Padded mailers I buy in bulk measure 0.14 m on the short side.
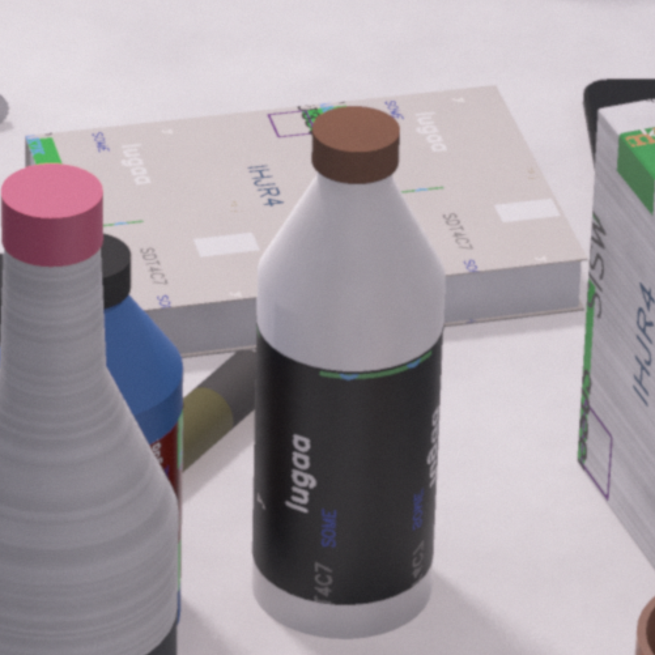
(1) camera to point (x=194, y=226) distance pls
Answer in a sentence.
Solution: That's 2 m.
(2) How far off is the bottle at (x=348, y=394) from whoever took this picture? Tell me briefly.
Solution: Maybe 1.77 m.
